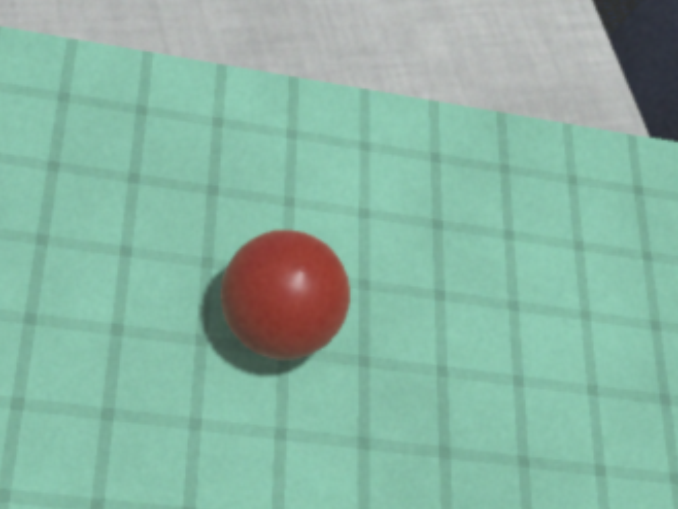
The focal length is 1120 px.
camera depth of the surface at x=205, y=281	389 mm
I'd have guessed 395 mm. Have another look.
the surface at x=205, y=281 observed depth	389 mm
